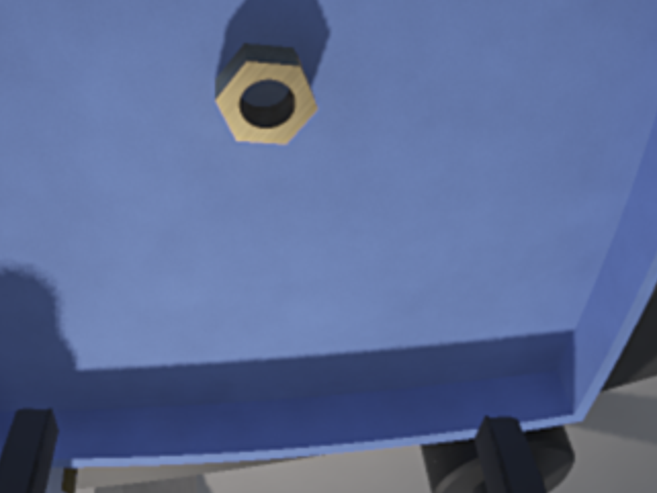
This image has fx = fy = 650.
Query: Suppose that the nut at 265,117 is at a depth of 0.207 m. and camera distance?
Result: 0.207 m
